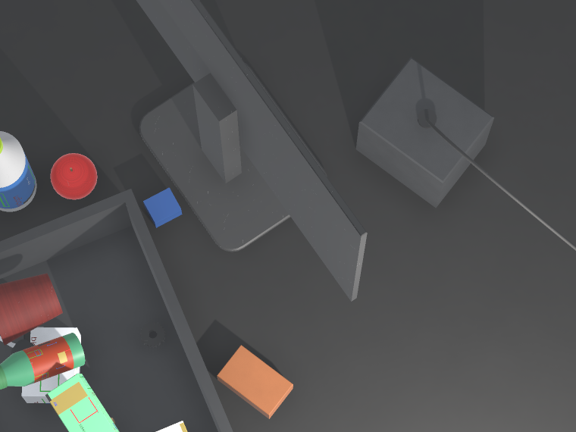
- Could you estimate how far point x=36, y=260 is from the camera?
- About 2.58 meters
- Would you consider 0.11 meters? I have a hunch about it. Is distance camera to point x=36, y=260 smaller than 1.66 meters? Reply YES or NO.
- NO
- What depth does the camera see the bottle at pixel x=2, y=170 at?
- About 2.48 meters
